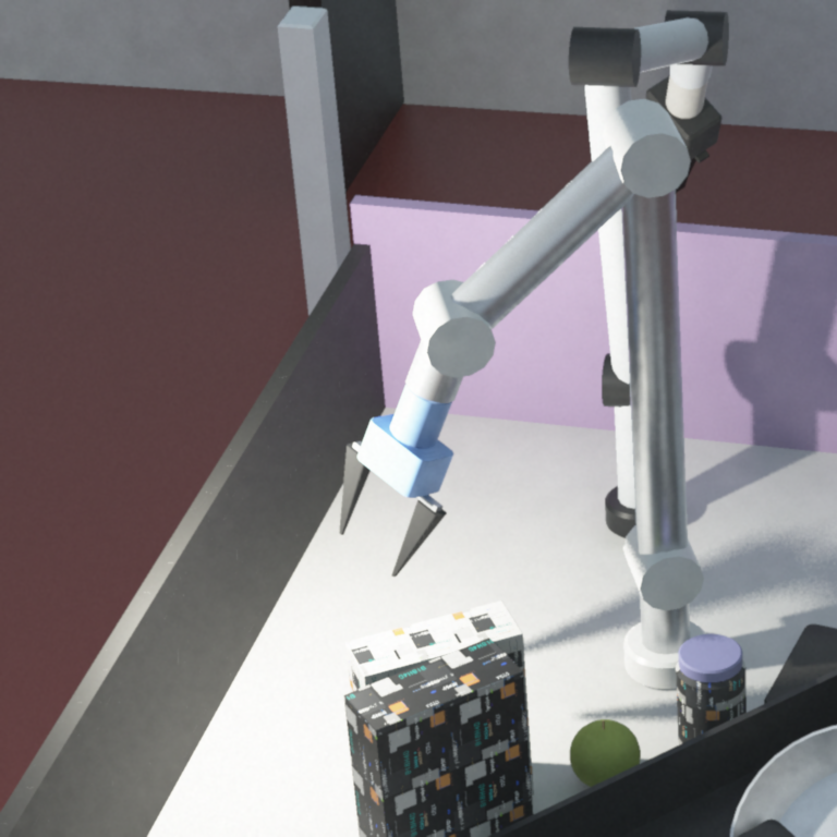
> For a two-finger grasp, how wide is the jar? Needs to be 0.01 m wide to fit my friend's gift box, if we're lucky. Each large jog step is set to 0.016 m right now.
~0.07 m
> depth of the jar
~2.99 m
